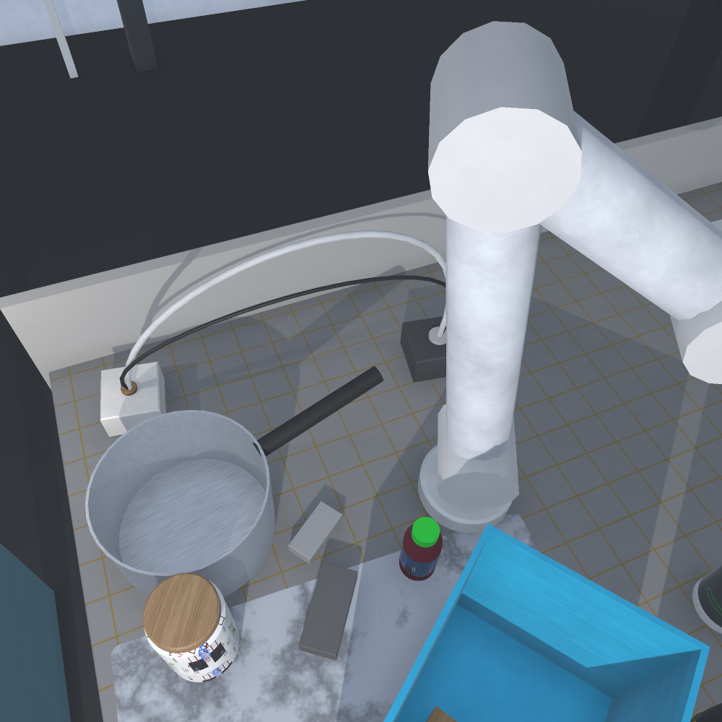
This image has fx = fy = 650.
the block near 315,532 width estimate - 3.5 centimeters
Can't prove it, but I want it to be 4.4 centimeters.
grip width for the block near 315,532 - 3.5 centimeters
